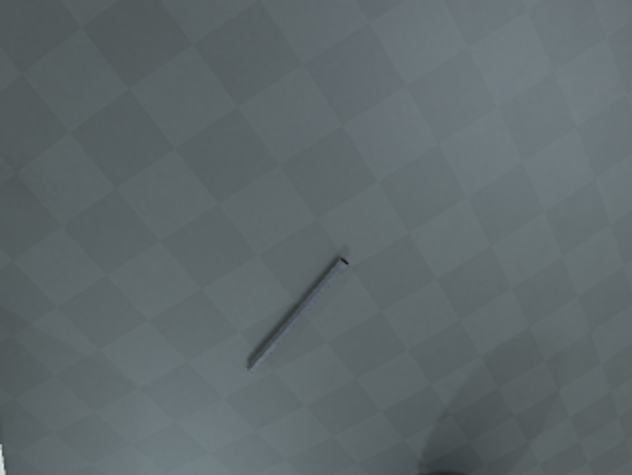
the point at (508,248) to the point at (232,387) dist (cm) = 11.6
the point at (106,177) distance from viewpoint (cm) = 19.3
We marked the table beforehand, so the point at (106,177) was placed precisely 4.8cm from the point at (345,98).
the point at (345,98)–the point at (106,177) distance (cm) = 4.8
